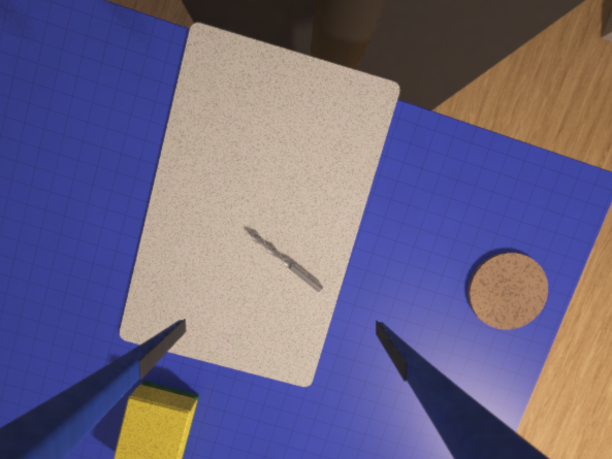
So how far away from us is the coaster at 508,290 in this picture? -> Its depth is about 284 millimeters.
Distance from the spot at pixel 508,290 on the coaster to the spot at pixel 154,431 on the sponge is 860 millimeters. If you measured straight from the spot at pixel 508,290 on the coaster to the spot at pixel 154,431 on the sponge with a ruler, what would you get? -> Straight line: 860 millimeters.
